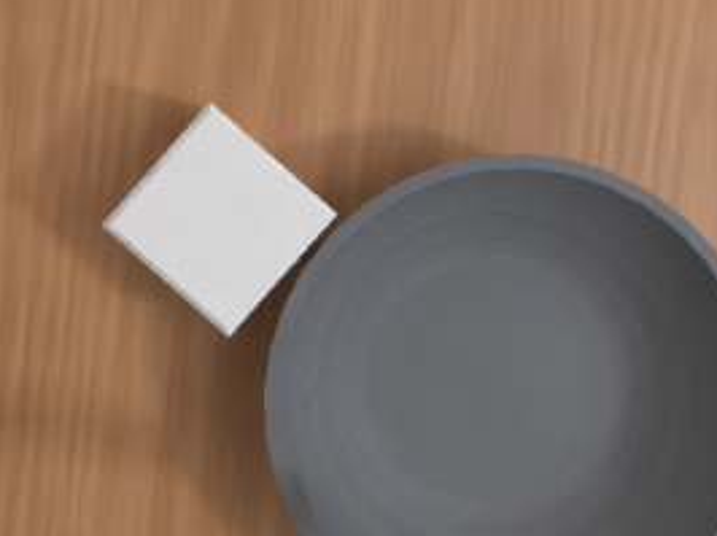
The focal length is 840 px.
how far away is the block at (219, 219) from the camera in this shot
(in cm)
17.1 cm
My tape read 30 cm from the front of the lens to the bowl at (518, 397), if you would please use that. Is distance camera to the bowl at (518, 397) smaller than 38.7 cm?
yes
